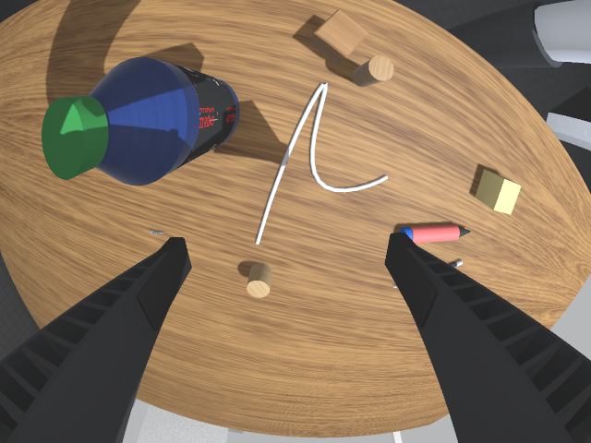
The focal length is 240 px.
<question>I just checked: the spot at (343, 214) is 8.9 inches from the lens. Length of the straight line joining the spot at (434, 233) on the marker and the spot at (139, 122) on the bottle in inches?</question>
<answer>10.1 inches</answer>
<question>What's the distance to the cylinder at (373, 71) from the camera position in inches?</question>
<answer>4.9 inches</answer>
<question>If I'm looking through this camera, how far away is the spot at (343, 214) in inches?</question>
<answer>8.9 inches</answer>
